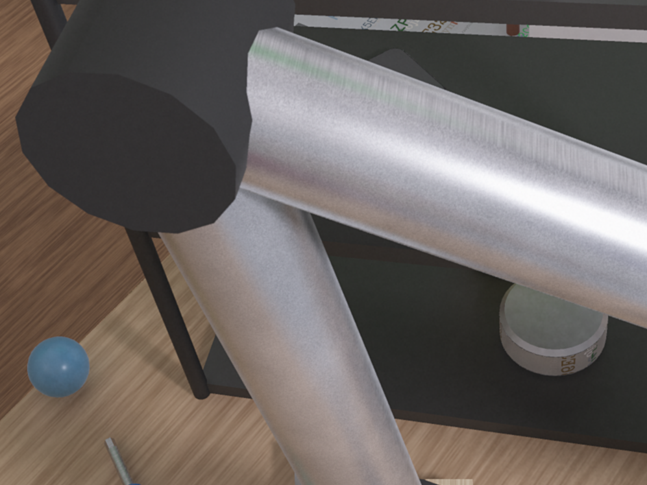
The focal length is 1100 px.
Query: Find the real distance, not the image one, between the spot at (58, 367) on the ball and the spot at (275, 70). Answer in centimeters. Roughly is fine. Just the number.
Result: 62
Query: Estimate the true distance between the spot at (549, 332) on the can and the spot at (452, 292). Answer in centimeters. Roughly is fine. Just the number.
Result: 11
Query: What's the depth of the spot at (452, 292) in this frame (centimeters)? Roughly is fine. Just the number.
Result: 95
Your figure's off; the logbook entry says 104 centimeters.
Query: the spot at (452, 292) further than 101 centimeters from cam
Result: Yep
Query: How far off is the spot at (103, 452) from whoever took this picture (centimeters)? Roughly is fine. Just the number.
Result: 100
